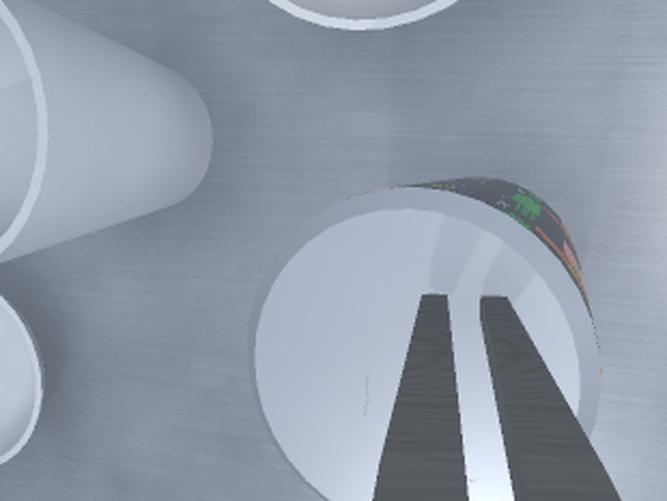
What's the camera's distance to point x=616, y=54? 18.7 centimetres
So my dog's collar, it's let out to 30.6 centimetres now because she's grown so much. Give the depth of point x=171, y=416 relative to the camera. 27.7 centimetres
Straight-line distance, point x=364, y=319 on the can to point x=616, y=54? 14.1 centimetres
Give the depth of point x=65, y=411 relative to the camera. 29.9 centimetres
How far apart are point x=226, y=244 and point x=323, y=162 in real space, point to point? 5.6 centimetres
